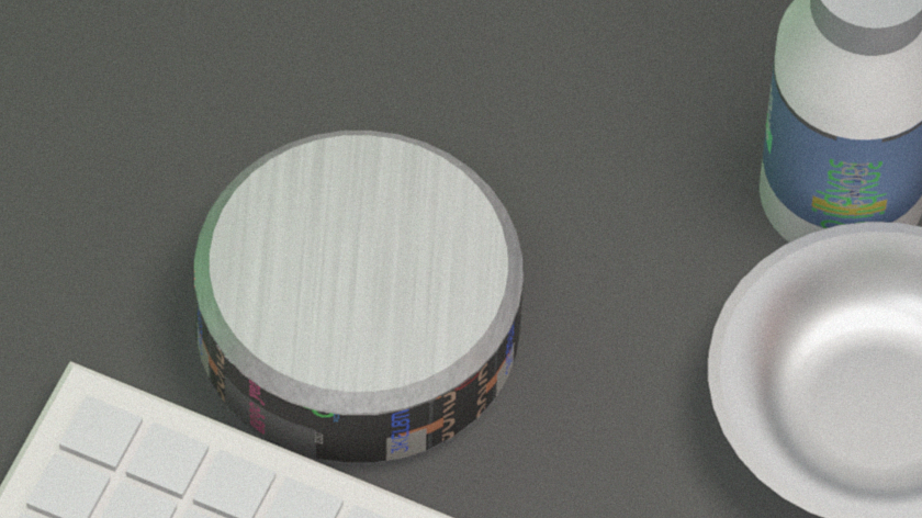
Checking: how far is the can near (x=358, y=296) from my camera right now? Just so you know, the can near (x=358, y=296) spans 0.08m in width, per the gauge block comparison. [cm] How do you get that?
Real size = 8.0 cm (as stated)
Edge pixels: (194, 297), (521, 297)
Size in the image = 521 - 194 = 327 px
Focal length ≈ 6180 px
Distance = focal length * real size / size in the image = 6180 * 8.0 / 327 = 151.2 cm
